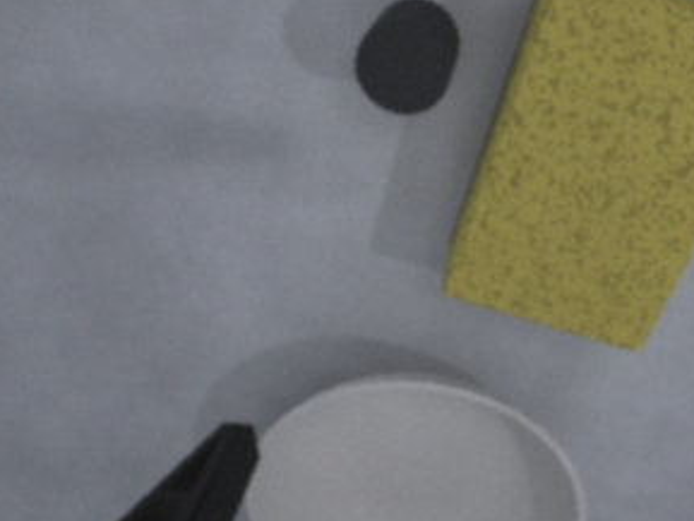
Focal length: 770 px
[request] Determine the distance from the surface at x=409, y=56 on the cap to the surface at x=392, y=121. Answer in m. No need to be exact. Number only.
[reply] 0.04
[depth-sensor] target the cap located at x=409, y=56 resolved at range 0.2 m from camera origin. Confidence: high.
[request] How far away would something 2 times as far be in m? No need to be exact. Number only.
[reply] 0.4
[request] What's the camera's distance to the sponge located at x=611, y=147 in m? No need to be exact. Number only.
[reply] 0.2
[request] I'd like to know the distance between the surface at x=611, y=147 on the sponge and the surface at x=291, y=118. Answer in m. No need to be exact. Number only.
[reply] 0.1
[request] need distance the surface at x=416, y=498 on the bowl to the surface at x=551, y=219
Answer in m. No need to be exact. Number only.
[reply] 0.16
